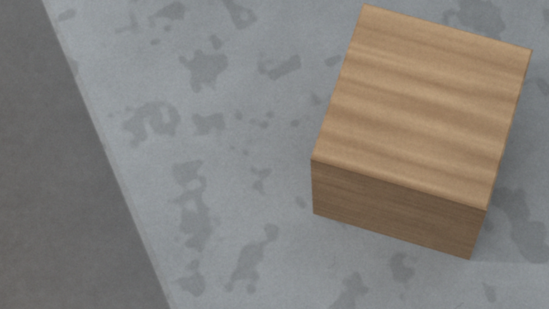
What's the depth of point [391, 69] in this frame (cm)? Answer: 34 cm from the camera.
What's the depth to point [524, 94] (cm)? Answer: Estimated at 38.6 cm.
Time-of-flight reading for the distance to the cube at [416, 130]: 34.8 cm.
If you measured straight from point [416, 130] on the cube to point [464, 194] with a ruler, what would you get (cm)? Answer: Straight line: 2.2 cm.
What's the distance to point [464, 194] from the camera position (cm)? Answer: The depth is 34.1 cm.
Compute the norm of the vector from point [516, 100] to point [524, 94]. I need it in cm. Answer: It comes to 5.4 cm.
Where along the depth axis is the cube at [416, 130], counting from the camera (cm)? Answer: The camera is 34.8 cm from the cube at [416, 130].
